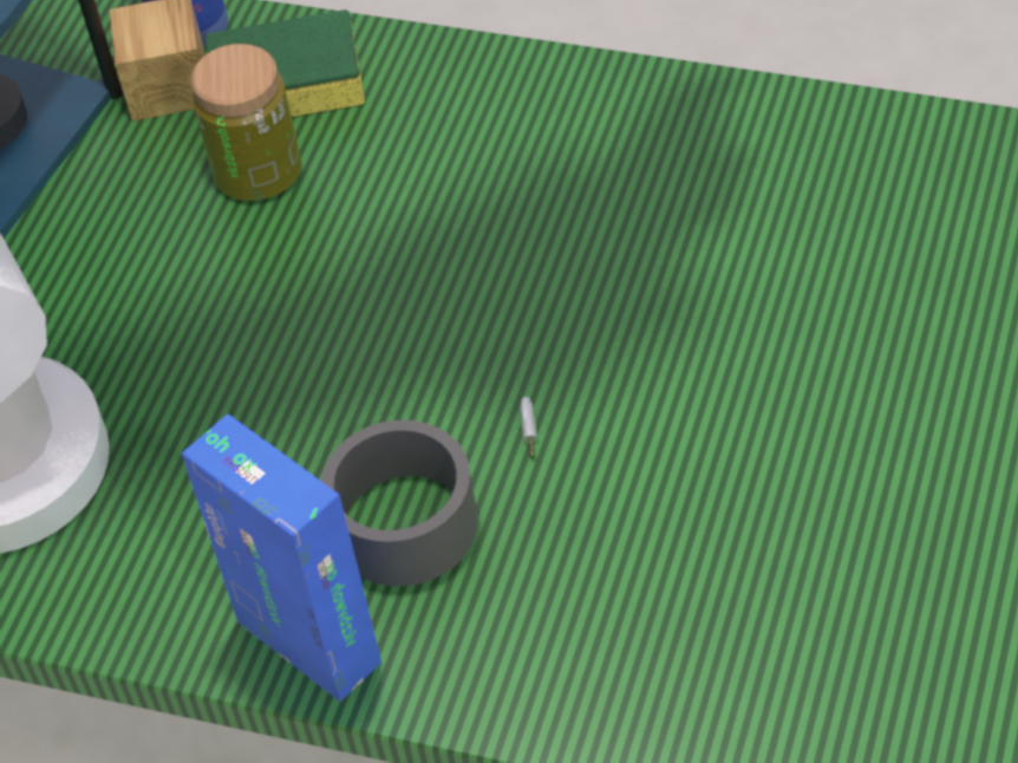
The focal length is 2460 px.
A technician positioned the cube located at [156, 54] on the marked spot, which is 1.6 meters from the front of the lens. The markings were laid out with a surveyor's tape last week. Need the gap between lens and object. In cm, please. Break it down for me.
Depth = 160.0 cm (given)
So the depth is 160.0 cm.
